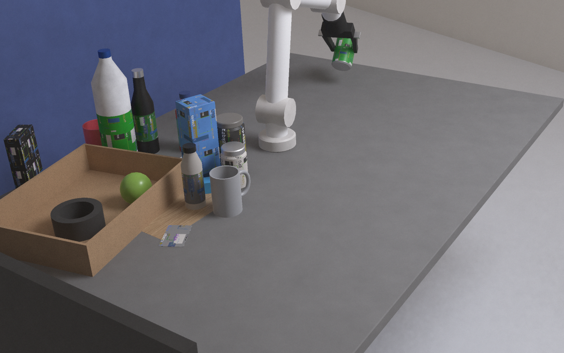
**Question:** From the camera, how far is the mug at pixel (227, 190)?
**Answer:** 1.54 metres

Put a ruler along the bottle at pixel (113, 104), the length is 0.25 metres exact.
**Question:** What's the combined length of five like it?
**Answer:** 1.25 metres

